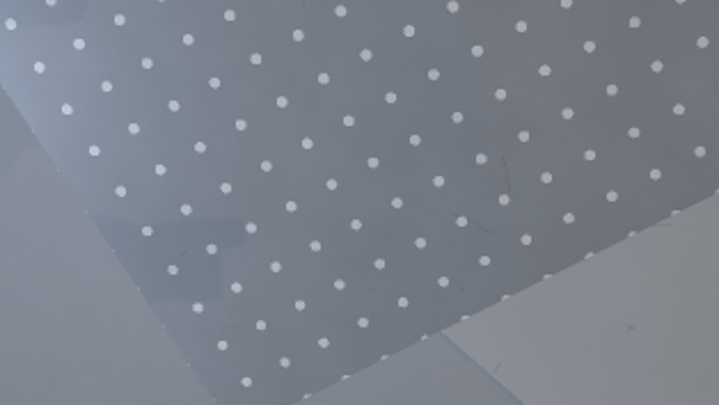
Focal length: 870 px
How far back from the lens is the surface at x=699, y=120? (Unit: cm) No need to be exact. roughly 28 centimetres
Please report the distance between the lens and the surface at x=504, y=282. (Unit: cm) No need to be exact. roughly 31 centimetres
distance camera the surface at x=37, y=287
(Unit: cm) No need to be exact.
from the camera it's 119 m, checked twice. It looks closer to 119 centimetres, so I'd double-check that 119 m.
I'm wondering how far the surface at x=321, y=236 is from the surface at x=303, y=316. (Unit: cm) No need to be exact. roughly 3 centimetres
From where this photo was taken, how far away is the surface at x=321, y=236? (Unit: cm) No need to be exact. roughly 32 centimetres
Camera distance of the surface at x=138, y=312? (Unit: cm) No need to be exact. roughly 119 centimetres
